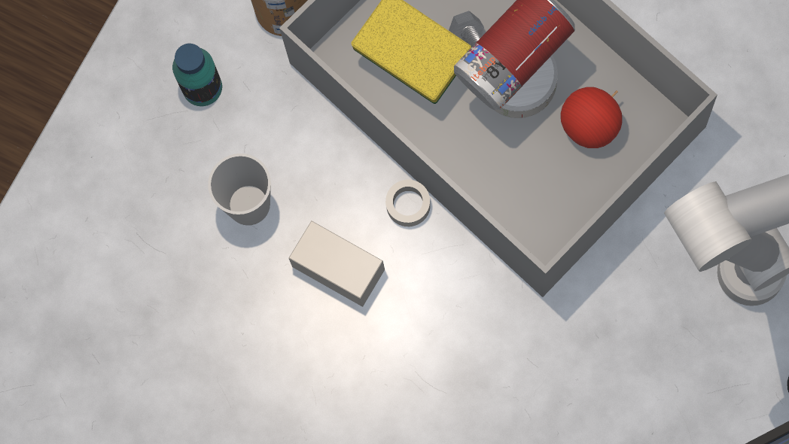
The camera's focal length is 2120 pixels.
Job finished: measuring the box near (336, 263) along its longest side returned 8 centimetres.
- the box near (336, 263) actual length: 8 centimetres
